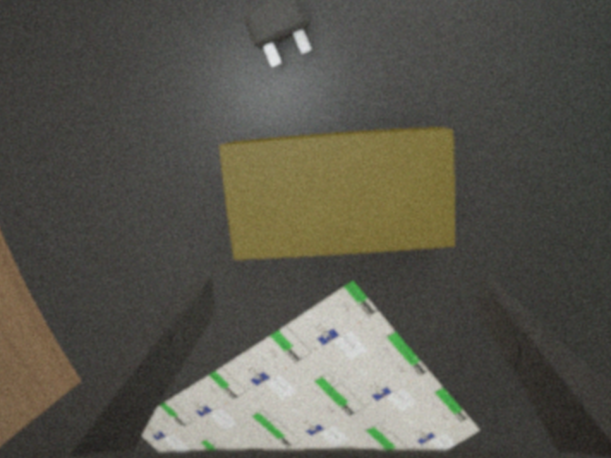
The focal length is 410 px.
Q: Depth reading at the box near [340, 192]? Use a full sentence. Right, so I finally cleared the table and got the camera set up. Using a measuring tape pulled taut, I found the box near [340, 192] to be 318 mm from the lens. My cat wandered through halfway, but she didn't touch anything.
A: Seen from the camera, the box near [340, 192] lies at a depth of 318 mm.
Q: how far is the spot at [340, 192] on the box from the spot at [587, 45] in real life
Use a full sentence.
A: The direct distance between the spot at [340, 192] on the box and the spot at [587, 45] works out to 277 mm.
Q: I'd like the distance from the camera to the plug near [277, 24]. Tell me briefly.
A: The depth of the plug near [277, 24] is 302 mm.
